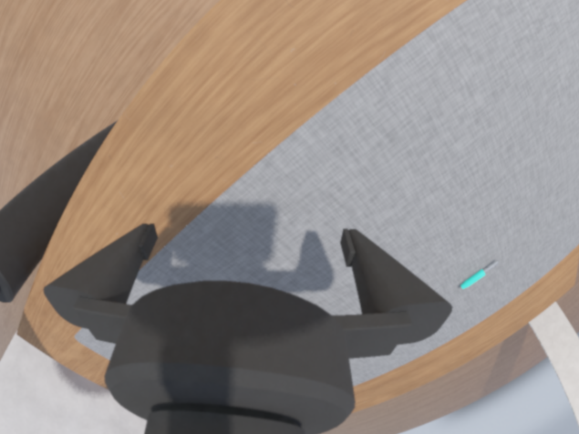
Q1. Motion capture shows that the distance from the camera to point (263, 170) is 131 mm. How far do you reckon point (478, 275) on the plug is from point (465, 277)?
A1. about 10 mm

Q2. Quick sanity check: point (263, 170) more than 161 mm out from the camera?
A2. no

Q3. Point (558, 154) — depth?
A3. about 132 mm

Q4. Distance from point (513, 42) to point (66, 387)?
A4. about 608 mm

